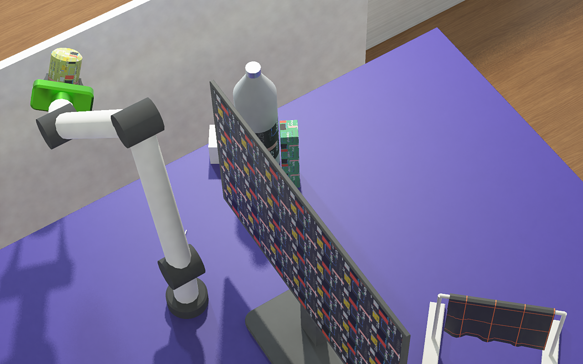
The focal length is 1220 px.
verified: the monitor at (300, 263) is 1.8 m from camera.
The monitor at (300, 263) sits 1.8 m from the camera.
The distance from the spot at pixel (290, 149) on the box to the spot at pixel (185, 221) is 0.23 m.
